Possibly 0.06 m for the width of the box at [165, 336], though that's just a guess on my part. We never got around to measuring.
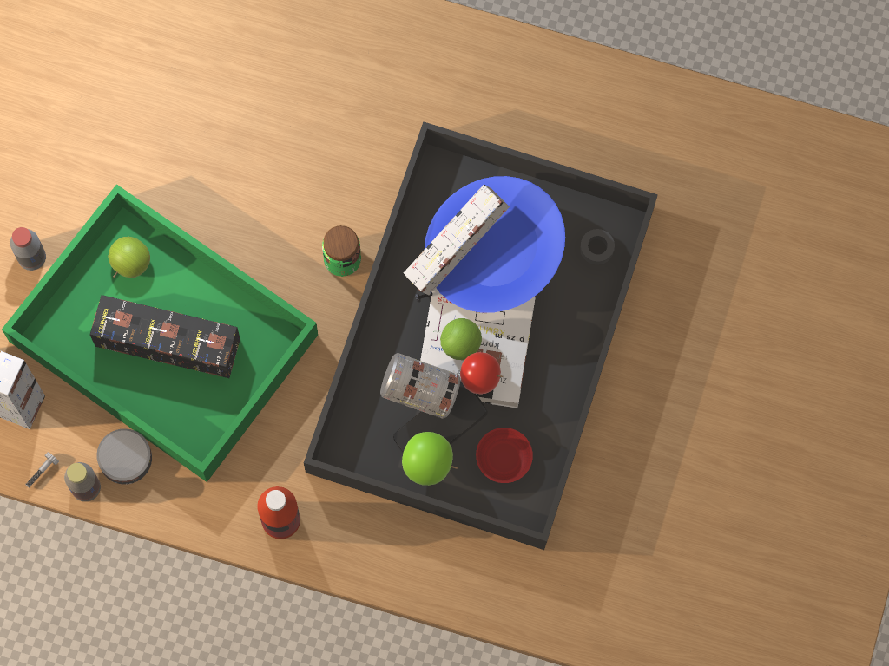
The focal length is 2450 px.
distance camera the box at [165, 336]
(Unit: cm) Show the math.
Real span: about 8.1 cm
Endpoints: (159, 360), (170, 311)
Span in pixels = sqrt((170 - 159)^2 + (360 - 311)^2) = 50 px
Depth = focal length * real span / span in pixels = 2450 * 8.1 / 50 = 396.9 cm
